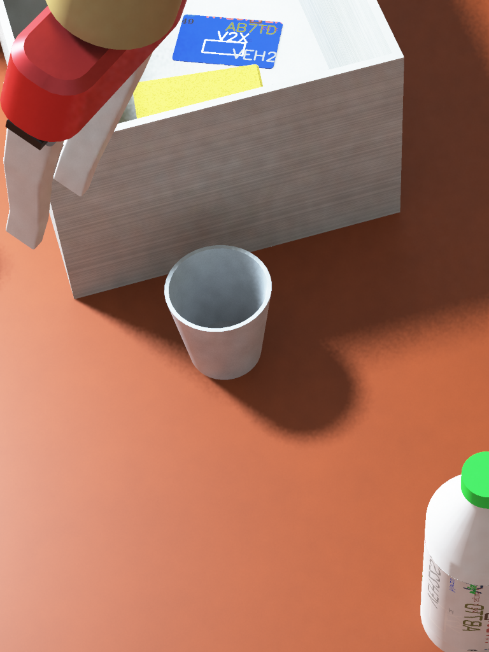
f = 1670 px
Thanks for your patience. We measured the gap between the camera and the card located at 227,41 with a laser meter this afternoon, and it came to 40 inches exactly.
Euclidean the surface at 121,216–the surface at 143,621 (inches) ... 8
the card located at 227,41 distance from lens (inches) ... 40
